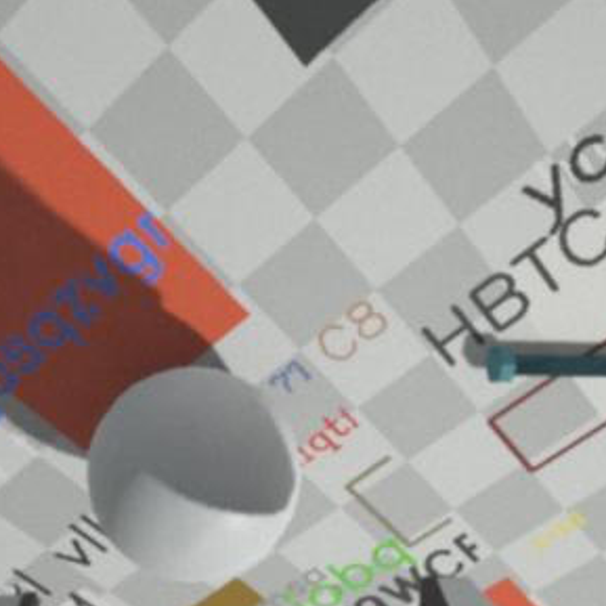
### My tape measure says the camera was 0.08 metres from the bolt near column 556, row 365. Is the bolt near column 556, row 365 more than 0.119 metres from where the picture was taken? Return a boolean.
false

